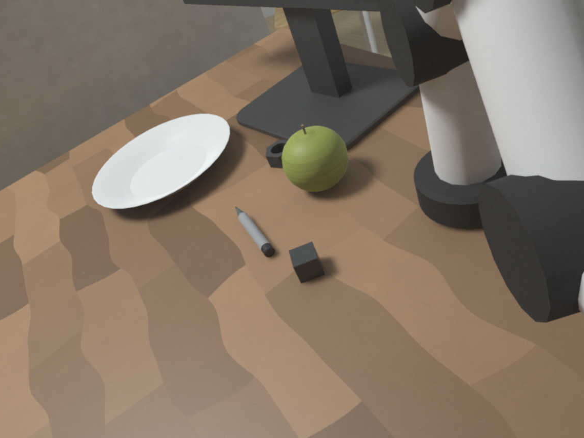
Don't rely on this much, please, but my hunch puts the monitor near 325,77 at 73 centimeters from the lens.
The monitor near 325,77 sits 61.3 centimeters from the camera.
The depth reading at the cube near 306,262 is 40.6 centimeters.
